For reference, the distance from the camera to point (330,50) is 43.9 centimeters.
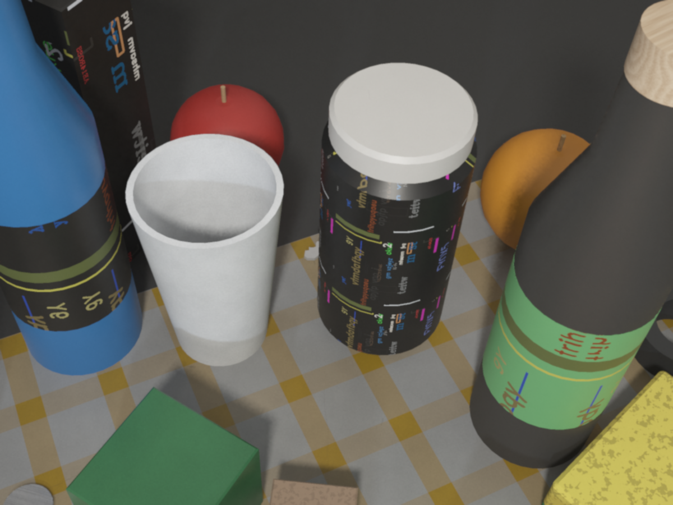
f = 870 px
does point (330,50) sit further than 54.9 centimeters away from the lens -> No
